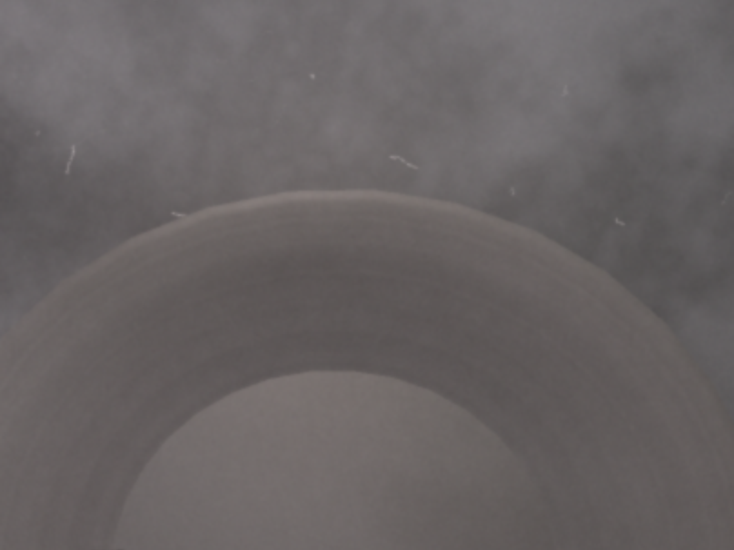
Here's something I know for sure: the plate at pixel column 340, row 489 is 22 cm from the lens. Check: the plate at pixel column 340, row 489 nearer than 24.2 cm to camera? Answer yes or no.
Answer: Yes
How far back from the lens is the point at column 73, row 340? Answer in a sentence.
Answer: Measured from the camera, the point at column 73, row 340 is 19 cm away.
